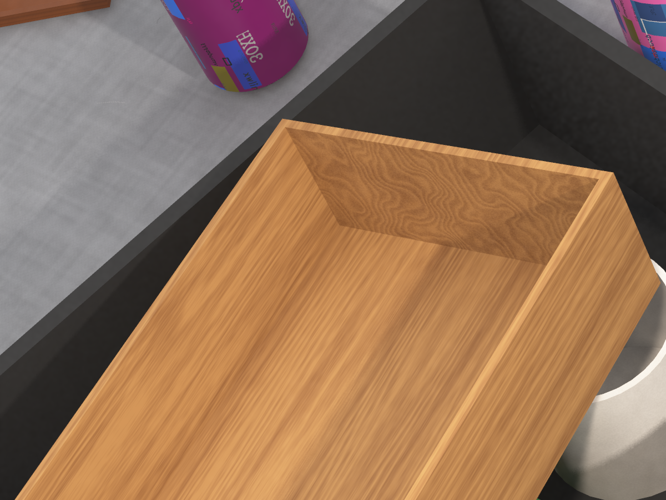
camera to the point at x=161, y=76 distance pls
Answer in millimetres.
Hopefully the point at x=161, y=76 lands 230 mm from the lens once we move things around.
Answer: 1270
